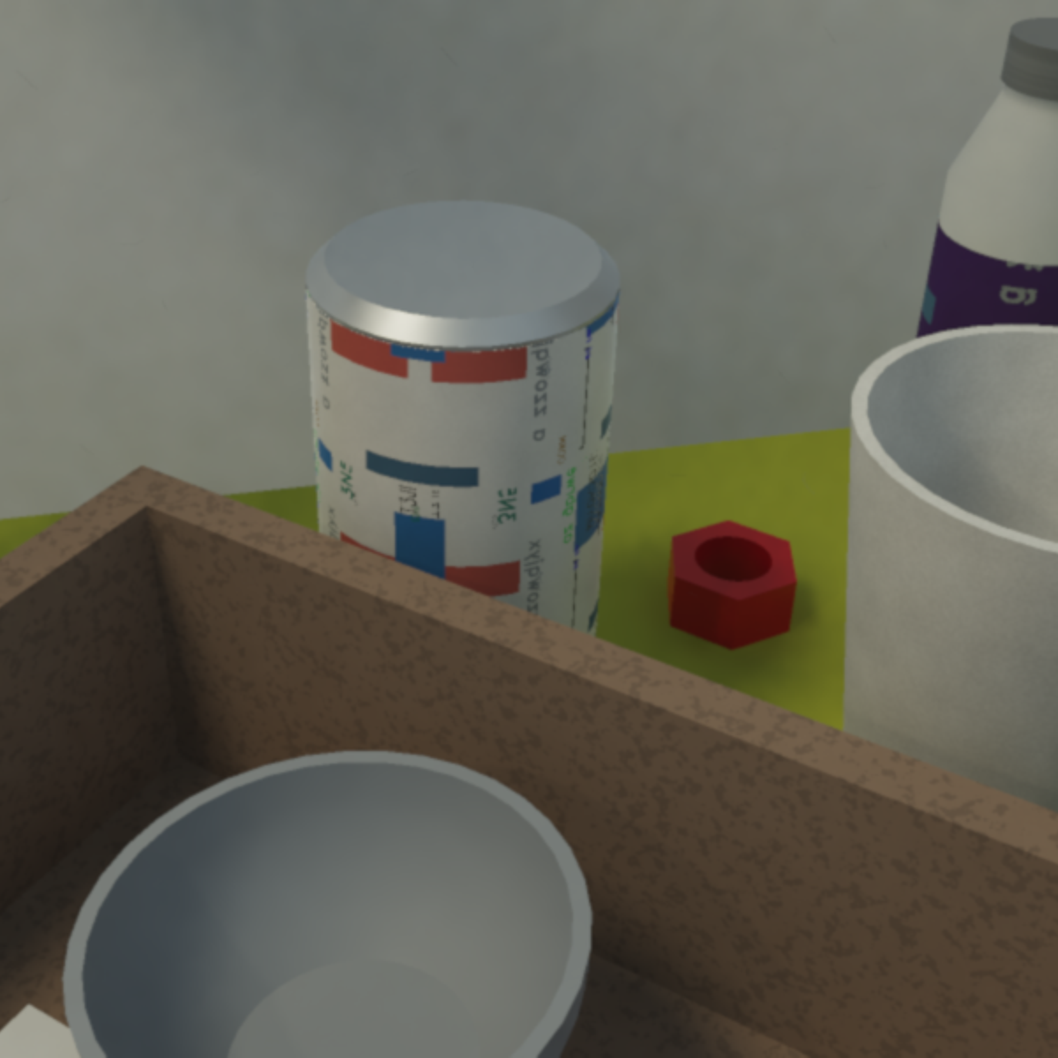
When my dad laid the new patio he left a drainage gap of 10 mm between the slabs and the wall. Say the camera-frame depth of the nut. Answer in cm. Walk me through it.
Physical size: about 3.3 cm
Edge pixels: (669, 579), (794, 591)
Apparent size = sqrt((794 - 669)^2 + (591 - 579)^2) = 126 px
Focal length: about 1570 px
Distance = focal length * physical size / apparent size = 1570 * 3.3 / 126 = 41.1 cm
